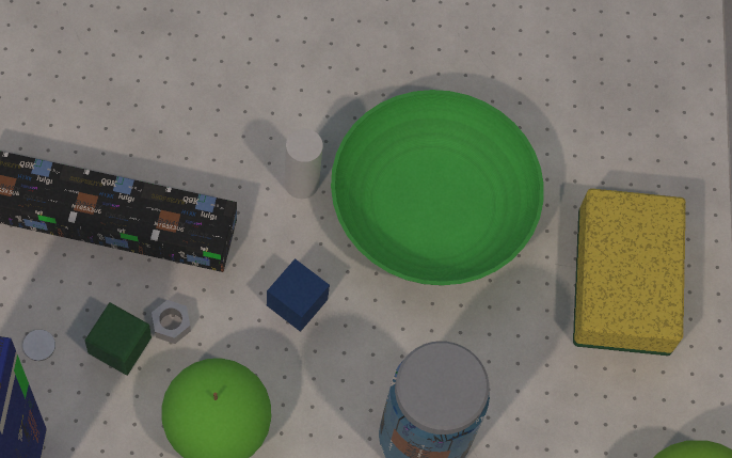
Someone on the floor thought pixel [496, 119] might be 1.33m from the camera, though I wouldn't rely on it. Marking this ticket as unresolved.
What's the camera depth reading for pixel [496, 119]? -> approximately 1.3m
